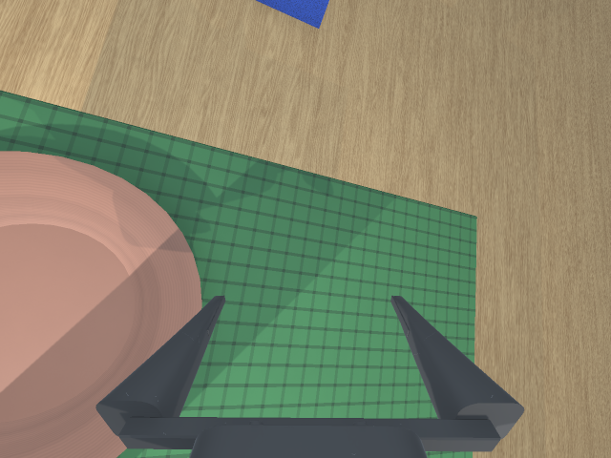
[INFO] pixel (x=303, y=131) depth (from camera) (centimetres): 105
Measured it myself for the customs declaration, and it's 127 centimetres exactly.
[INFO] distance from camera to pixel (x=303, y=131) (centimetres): 127
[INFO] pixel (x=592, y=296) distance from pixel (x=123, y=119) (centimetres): 347
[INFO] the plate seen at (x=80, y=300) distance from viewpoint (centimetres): 19
